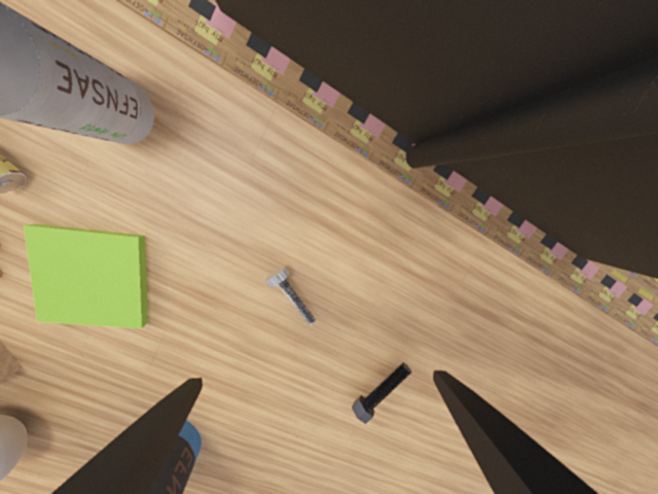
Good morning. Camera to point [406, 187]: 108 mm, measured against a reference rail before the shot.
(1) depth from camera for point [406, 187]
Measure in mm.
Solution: 108 mm
